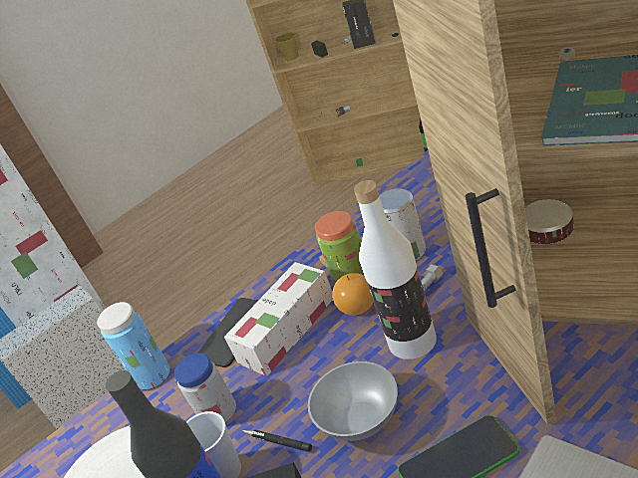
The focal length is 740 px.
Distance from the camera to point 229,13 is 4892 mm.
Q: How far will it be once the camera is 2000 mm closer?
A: 2892 mm
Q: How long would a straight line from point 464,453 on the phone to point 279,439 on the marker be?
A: About 354 mm
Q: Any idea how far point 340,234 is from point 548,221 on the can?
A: About 454 mm
